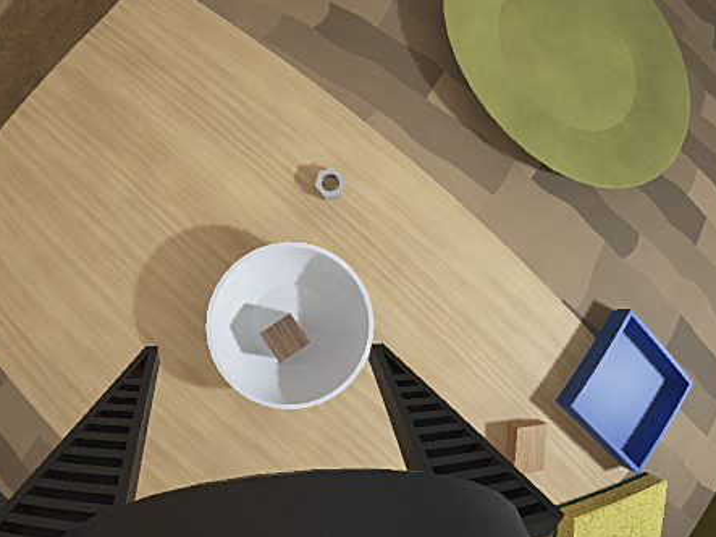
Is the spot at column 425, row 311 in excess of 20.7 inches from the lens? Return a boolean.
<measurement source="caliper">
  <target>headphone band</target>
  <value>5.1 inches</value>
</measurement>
false
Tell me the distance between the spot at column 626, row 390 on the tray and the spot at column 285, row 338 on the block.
11.1 inches
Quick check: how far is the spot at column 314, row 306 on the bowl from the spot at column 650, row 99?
13.9 inches
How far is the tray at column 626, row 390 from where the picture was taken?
14 inches
